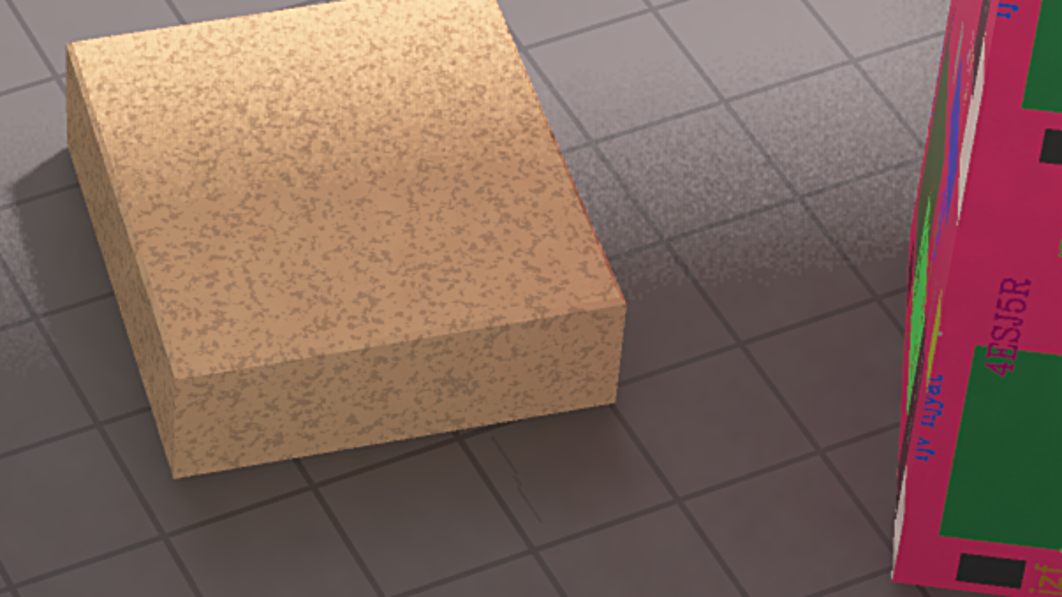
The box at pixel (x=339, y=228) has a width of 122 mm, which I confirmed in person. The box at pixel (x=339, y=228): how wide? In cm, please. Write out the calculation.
Actual span ~ 12.2 cm (as stated)
Answer: 12.2 cm
